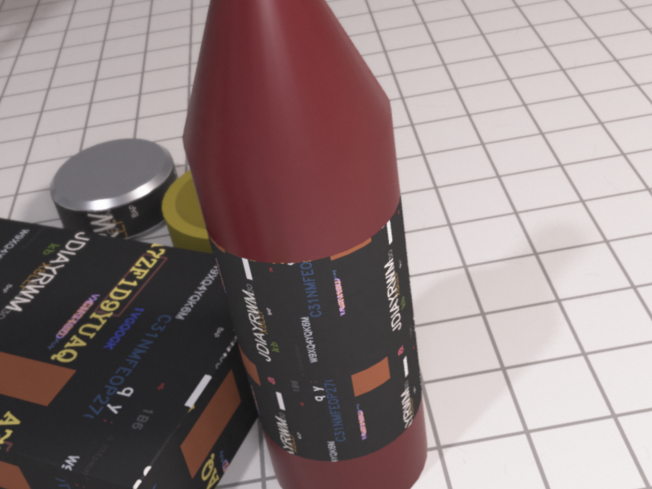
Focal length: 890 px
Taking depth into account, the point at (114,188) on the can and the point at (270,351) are 28 cm apart.
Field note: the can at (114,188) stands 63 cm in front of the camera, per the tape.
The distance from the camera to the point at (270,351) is 37 cm.
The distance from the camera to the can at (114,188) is 63 cm.
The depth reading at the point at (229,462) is 47 cm.
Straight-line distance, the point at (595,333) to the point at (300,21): 29 cm.
